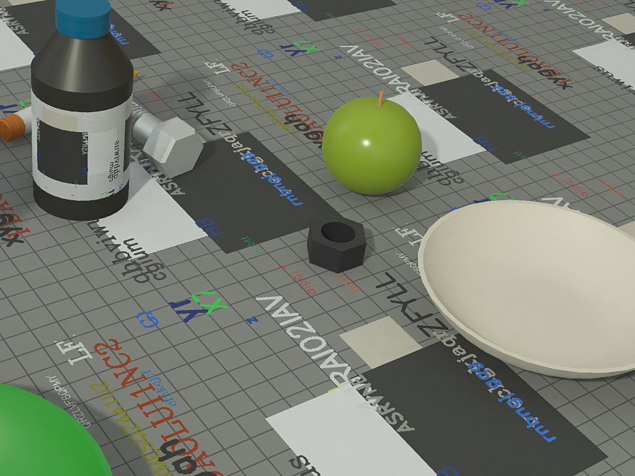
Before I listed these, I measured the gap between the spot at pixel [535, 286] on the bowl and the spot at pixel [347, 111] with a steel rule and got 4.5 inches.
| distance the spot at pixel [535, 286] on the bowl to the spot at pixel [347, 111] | 4.5 inches |
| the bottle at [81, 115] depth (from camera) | 18.4 inches |
